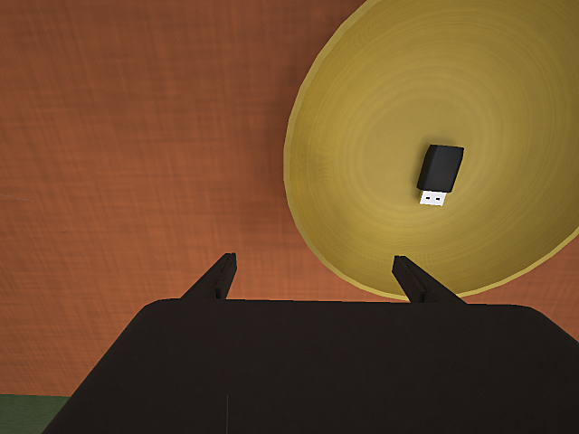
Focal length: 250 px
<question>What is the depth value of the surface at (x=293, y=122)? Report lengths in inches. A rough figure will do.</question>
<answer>4</answer>
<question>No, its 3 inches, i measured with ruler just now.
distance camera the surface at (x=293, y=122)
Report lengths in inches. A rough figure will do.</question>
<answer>3</answer>
